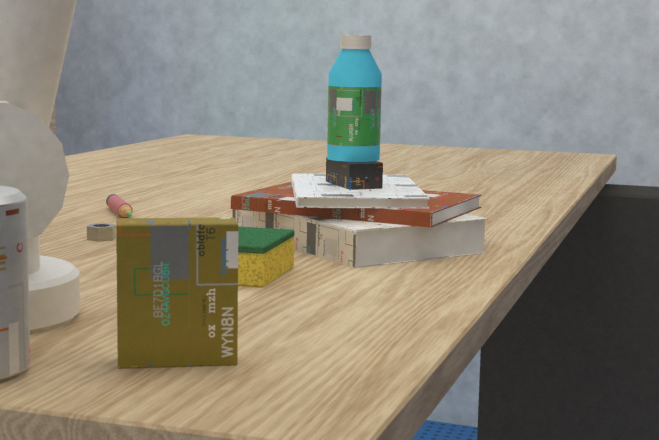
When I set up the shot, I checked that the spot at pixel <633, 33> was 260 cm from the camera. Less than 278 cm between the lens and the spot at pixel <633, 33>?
yep
